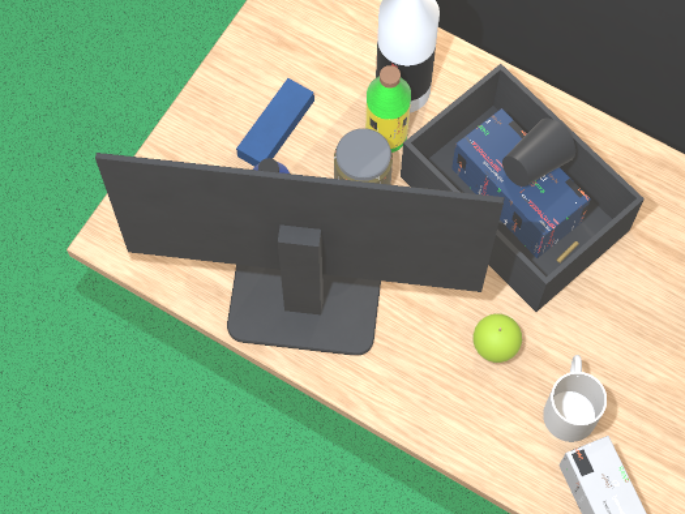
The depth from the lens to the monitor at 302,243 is 2 meters.
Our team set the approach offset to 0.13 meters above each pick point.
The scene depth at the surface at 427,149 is 2.31 meters.
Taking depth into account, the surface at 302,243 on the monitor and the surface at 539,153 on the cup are 0.42 meters apart.
